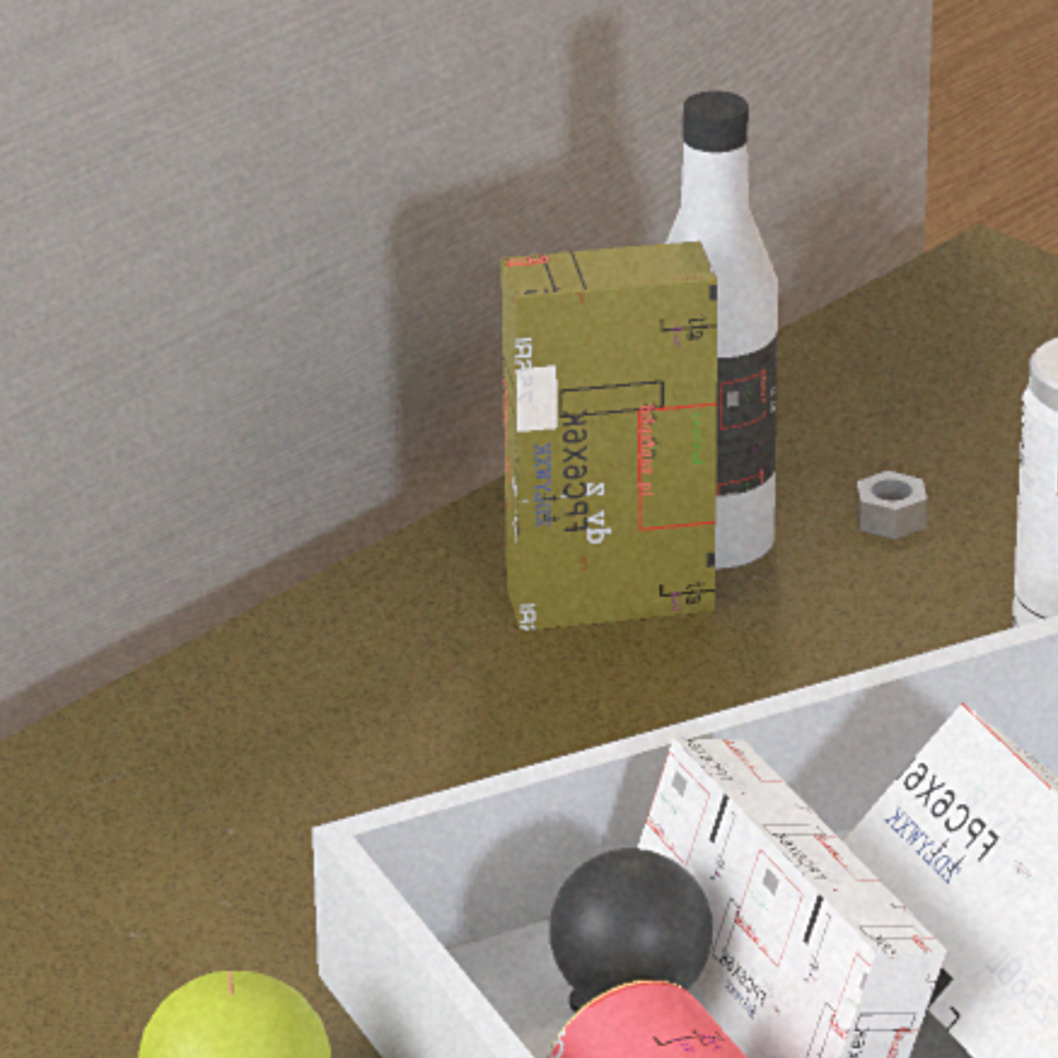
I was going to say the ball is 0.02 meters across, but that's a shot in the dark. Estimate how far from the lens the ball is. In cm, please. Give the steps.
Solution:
Real size ≈ 6.5 cm
Endpoints: (548, 932), (709, 911)
Size in the image = √((709 - 548)² + (932 - 911)²) = 162 px
Focal length ≈ 4930 px
Depth = focal length · real size / size in the image = 4930 · 6.5 / 162 = 197.8 cm
